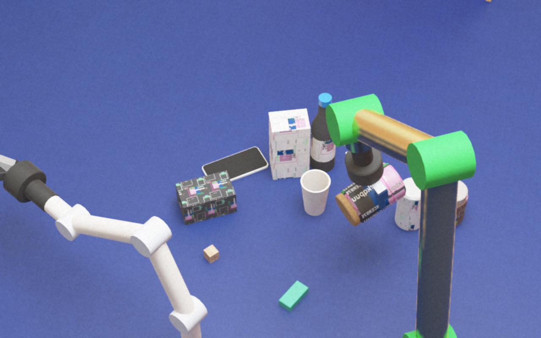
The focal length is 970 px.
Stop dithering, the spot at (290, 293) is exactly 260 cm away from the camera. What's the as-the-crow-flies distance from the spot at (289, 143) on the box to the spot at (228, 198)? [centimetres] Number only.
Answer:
24
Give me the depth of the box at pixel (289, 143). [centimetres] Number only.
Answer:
277
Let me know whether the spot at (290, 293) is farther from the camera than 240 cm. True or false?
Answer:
true
